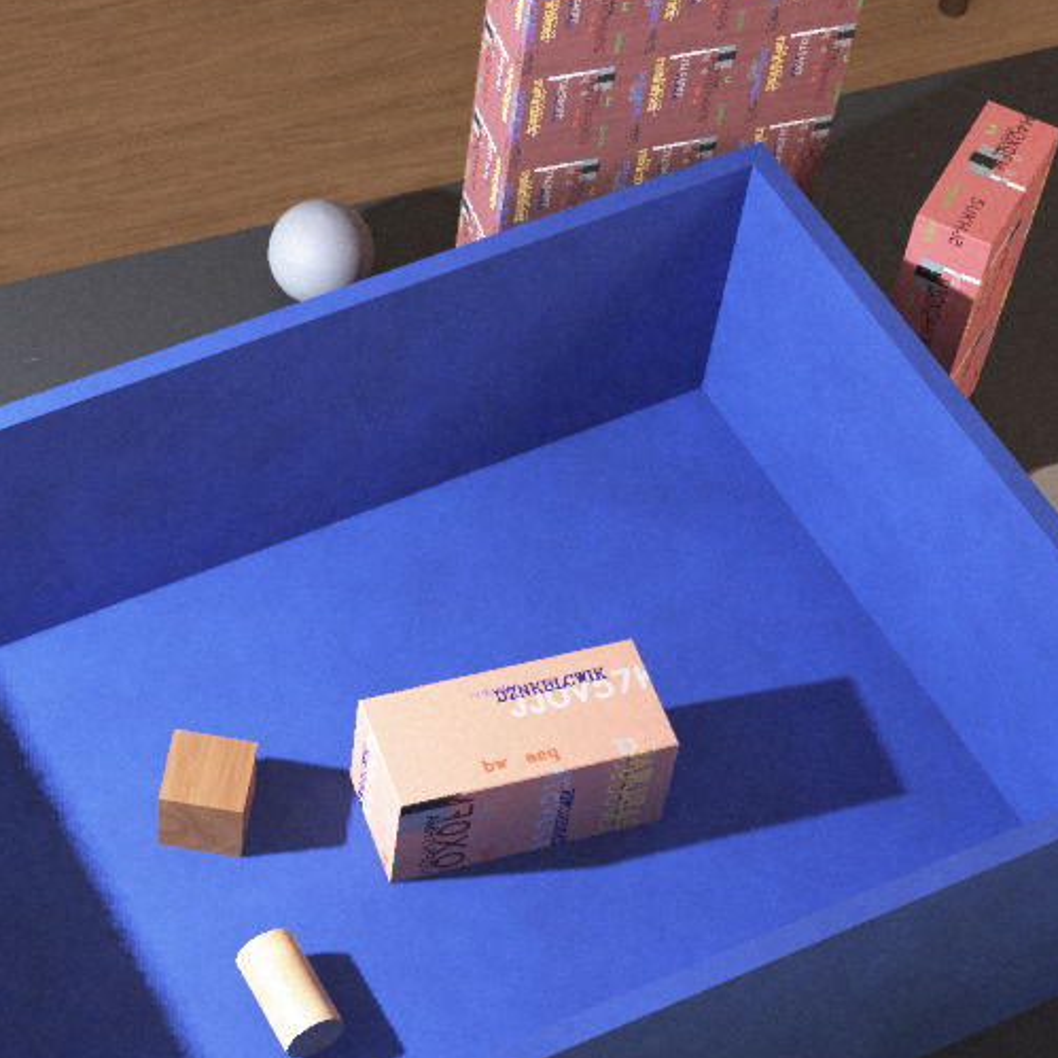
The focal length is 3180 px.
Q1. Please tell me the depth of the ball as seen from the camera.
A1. 1.68 metres.

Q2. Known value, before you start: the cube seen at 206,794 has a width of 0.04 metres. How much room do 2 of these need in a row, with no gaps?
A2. 0.08 metres.

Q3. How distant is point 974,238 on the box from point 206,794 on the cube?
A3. 0.42 metres.

